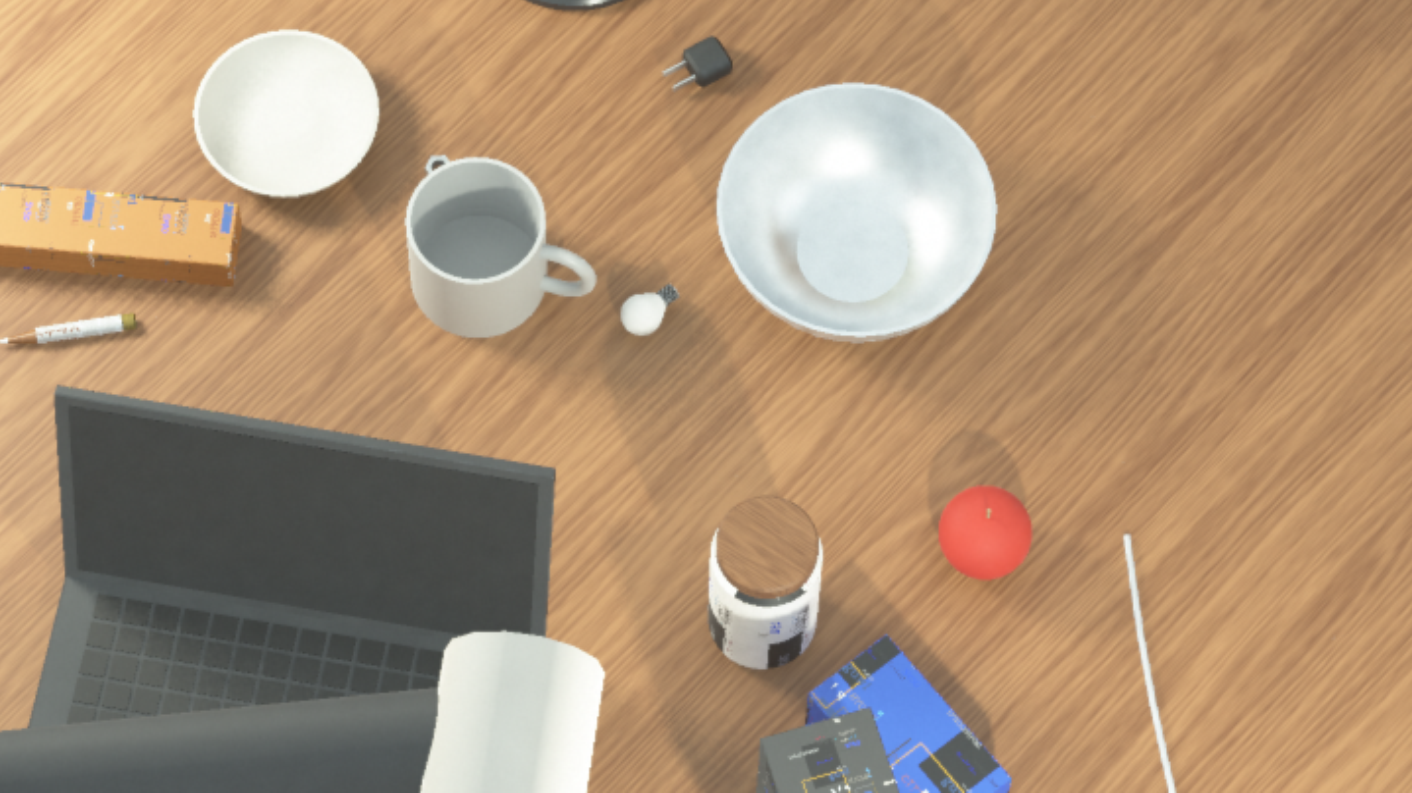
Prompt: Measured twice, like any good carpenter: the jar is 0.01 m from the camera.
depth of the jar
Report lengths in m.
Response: About 3.13 m, going by the photo. Is 0.01 m a typo?

